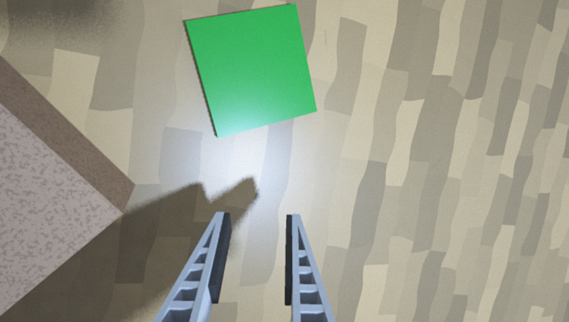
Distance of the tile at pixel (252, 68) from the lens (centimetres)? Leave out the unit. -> 15
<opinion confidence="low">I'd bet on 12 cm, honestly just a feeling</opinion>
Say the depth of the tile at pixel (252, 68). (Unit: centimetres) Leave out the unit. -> 15
